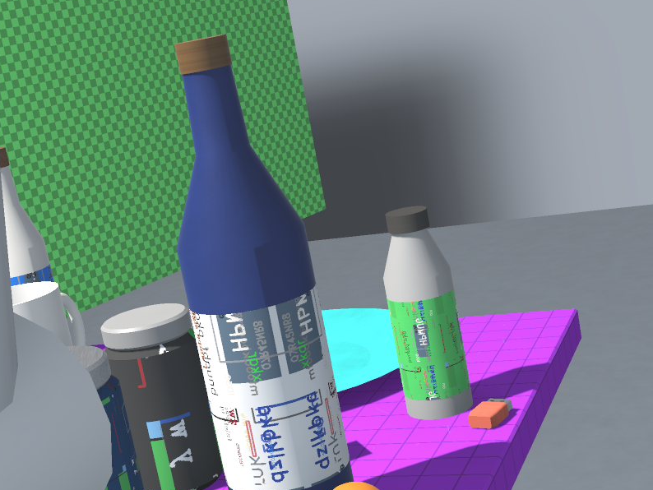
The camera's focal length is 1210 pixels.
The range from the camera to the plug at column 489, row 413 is 846 mm.
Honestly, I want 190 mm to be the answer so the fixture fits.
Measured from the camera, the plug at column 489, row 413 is 846 mm away.
